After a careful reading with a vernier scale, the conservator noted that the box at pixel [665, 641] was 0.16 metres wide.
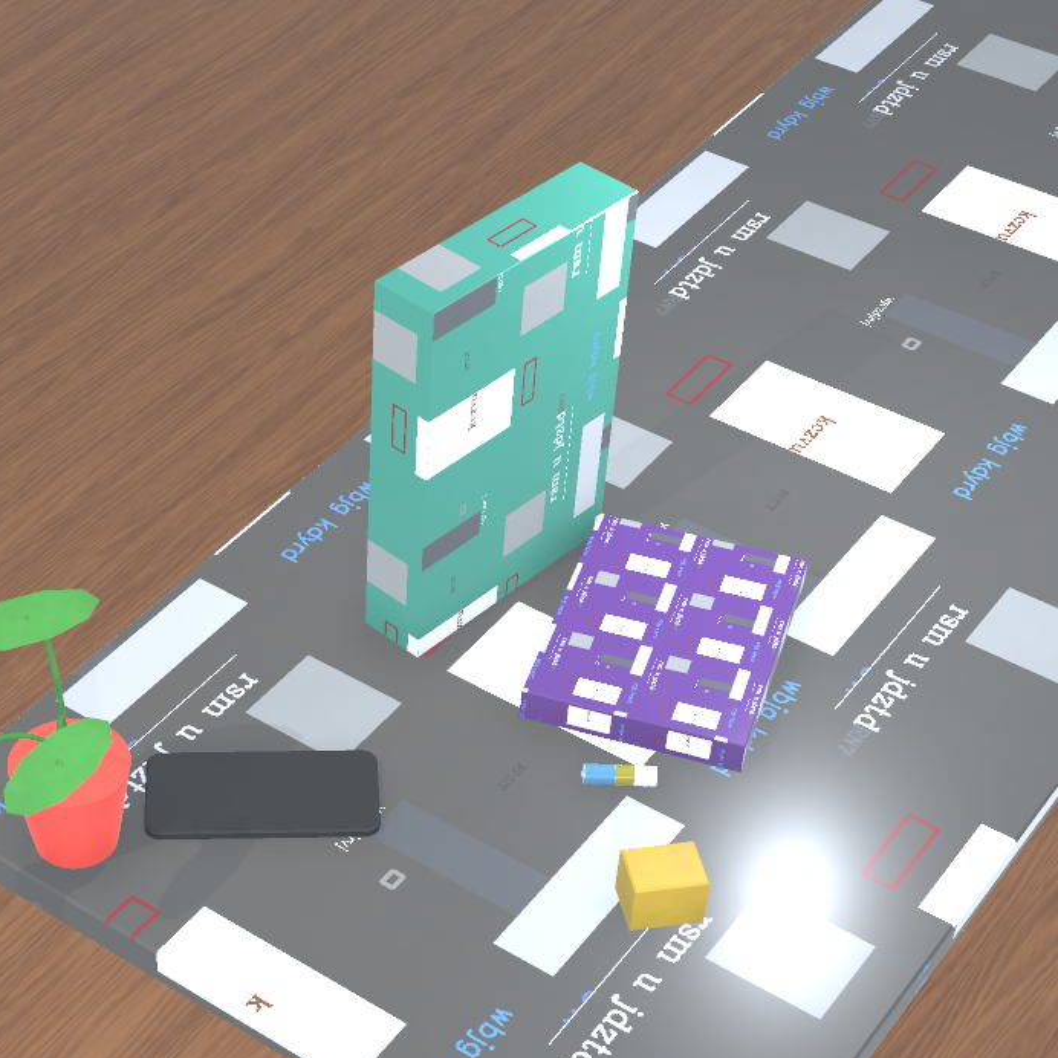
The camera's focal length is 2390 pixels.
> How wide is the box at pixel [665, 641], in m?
0.16 metres wide.
